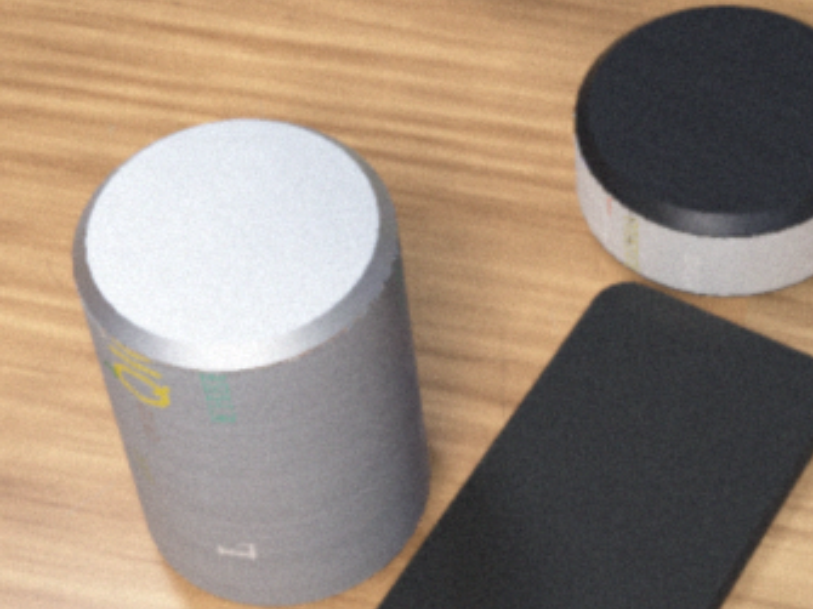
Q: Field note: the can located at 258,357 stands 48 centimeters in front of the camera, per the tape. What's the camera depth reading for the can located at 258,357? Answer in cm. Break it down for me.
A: Distance from the camera = 48.0 cm (as stated)
There's nothing to calculate: the depth is 48.0 cm.
